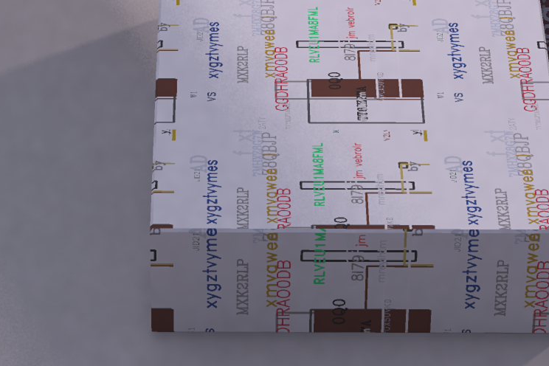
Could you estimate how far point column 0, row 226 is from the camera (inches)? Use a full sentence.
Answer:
Point column 0, row 226 sits 39.6 in from the camera.
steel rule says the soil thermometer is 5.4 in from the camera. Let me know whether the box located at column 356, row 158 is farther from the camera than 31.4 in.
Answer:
Yes.
